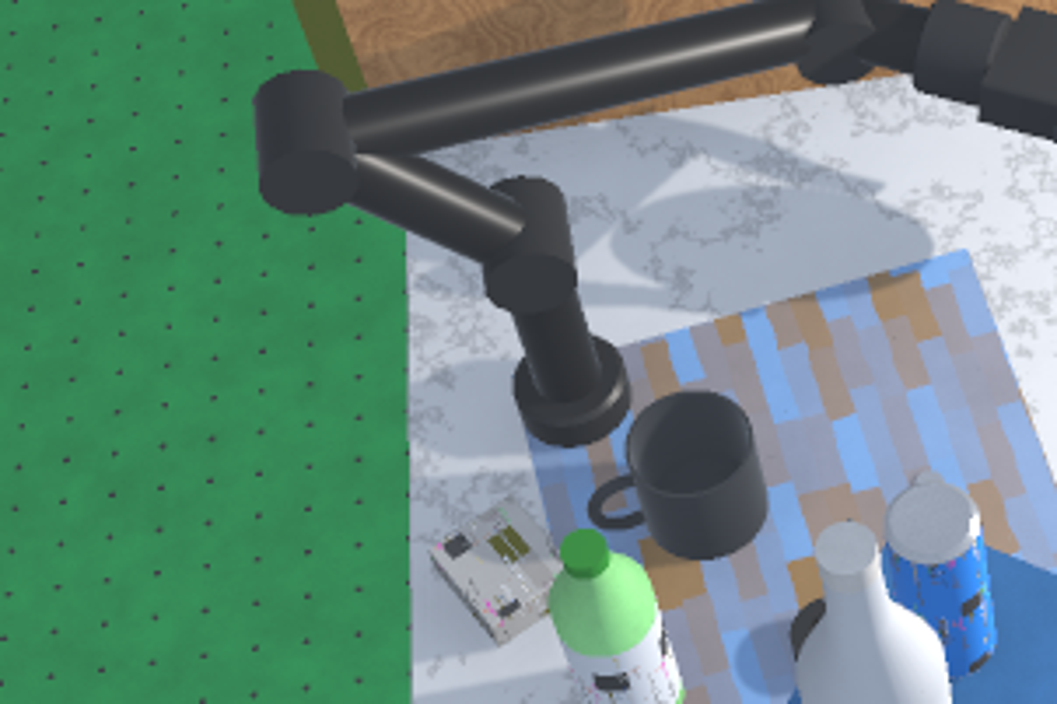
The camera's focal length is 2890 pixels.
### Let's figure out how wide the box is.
0.07 metres

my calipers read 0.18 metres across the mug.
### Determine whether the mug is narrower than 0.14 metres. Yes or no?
no

